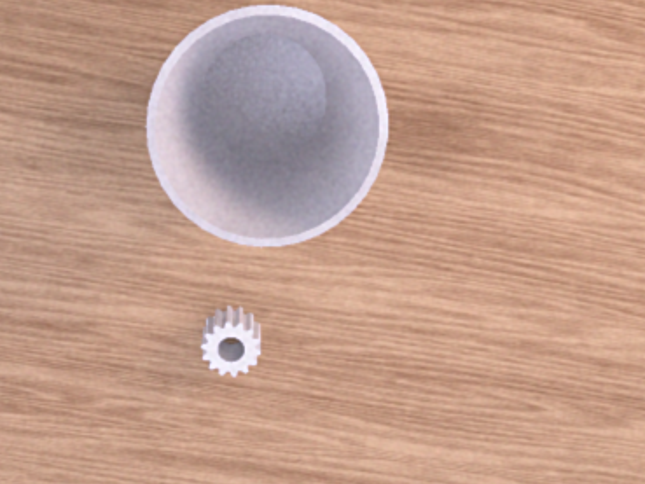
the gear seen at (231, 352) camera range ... 0.412 m
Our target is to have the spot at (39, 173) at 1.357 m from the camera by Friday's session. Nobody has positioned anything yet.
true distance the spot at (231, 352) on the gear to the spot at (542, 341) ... 0.147 m
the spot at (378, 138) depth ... 0.319 m
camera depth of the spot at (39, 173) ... 0.389 m
